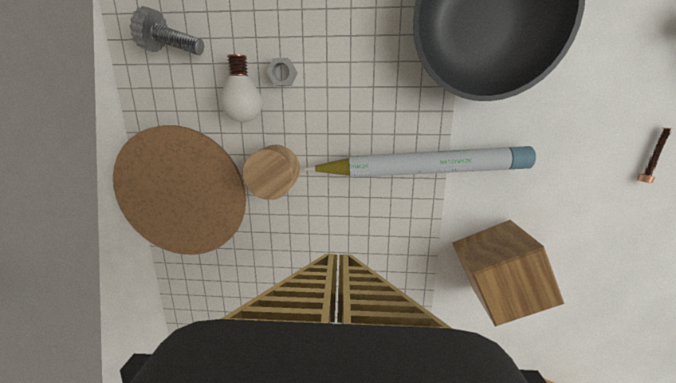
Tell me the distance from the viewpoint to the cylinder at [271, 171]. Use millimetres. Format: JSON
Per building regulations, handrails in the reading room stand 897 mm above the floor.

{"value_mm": 189}

